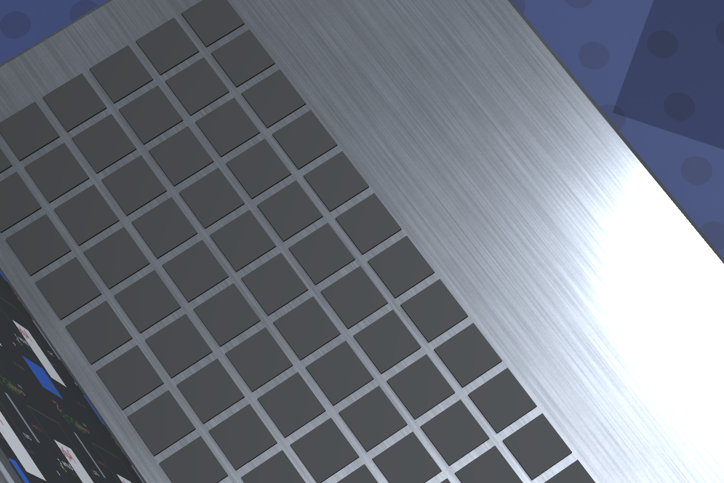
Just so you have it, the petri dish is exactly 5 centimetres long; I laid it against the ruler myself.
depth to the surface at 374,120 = 73.4 centimetres
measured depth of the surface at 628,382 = 69.8 centimetres
